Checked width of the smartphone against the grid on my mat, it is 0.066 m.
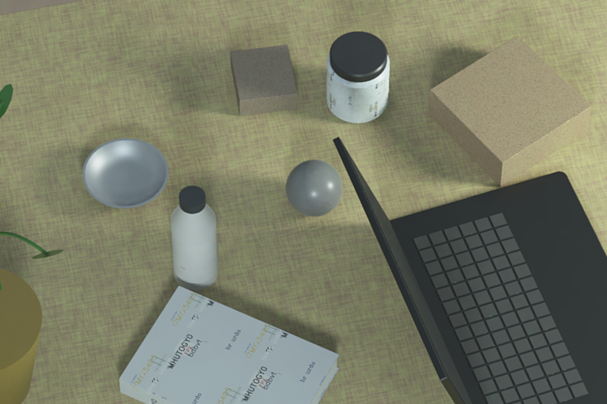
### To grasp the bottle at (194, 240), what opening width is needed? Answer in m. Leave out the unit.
0.05

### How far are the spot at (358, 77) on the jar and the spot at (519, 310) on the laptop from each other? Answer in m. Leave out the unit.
0.34

